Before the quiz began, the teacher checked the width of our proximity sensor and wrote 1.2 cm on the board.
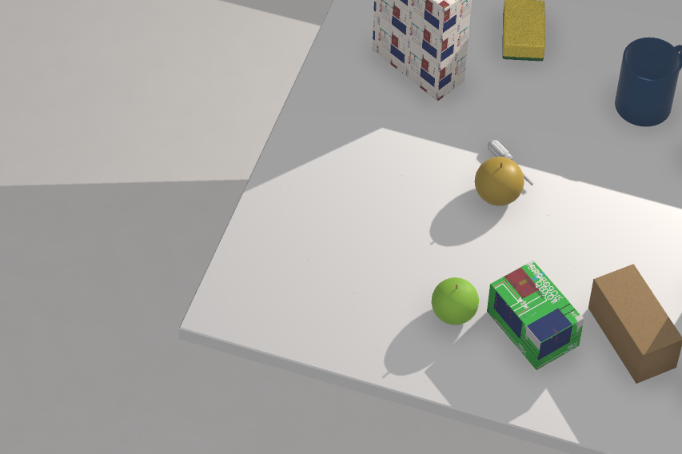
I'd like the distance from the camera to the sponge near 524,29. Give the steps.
Real size ≈ 6.4 cm
Opposite edges: (502, 29), (544, 30)
Apparent size = √((544 - 502)² + (30 - 29)²) = 42 px
Focal length ≈ 2110 px
Distance = focal length · real size / apparent size = 2110 · 6.4 / 42 = 321.5 cm
